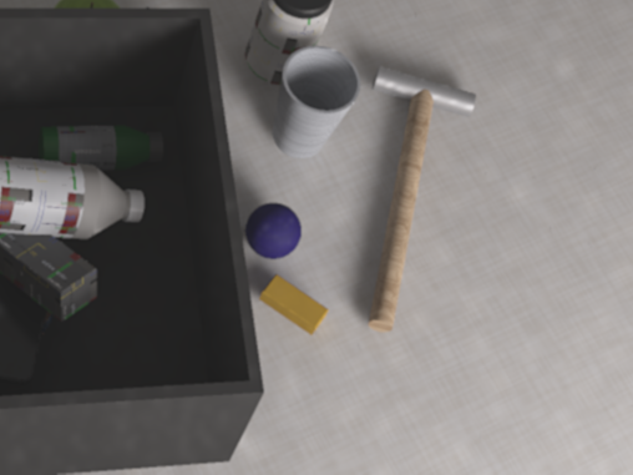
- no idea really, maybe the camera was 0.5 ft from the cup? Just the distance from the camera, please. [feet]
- 6.2 ft
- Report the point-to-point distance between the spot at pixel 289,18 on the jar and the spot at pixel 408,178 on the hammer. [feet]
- 0.7 ft
